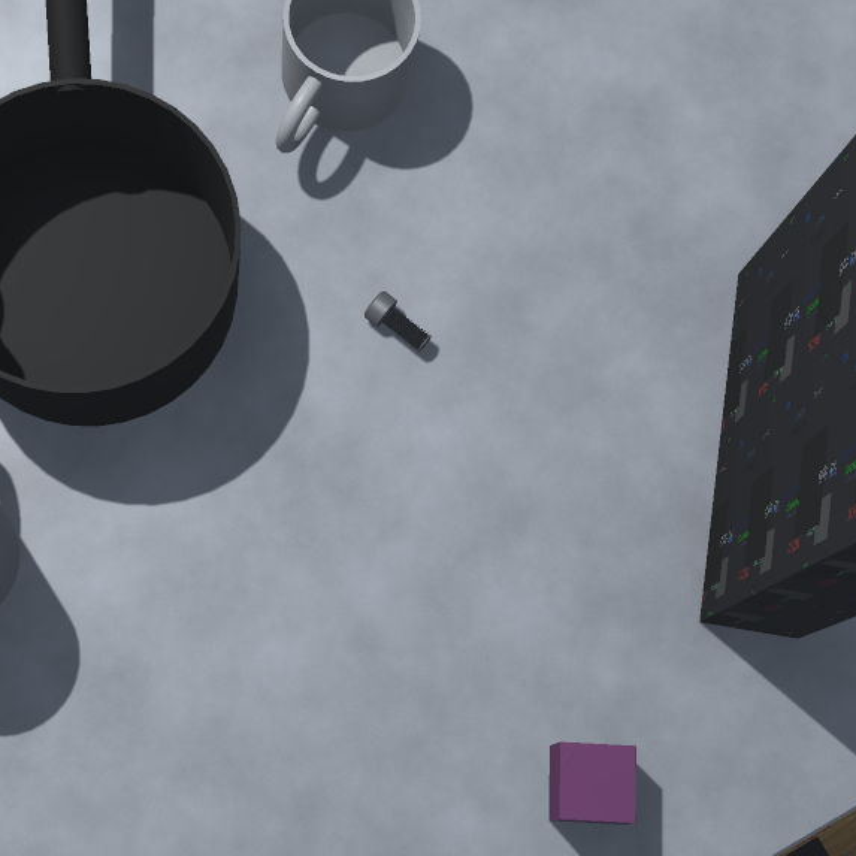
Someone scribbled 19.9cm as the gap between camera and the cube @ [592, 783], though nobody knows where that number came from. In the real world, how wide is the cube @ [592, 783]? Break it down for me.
Distance from the camera: about 101.5 cm
Endpoints: (551, 782), (636, 784)
Size in the image = sqrt((636 - 551)^2 + (784 - 782)^2) = 85 px
Focal length: about 2000 px
Physical size = distance from the camera * size in the image / focal length = 101.5 * 85 / 2000 = 4.3 cm
